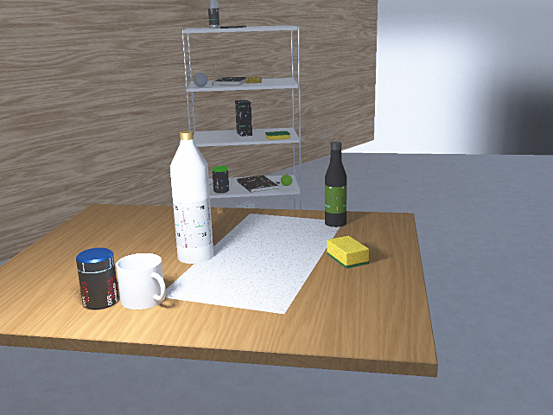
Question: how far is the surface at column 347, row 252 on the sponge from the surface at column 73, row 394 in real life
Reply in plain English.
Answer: ~144.6 cm

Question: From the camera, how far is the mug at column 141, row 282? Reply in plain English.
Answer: Depth: 119 cm.

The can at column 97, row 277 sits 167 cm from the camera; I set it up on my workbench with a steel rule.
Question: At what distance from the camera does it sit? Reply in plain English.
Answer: The camera is 167 cm from the can at column 97, row 277.

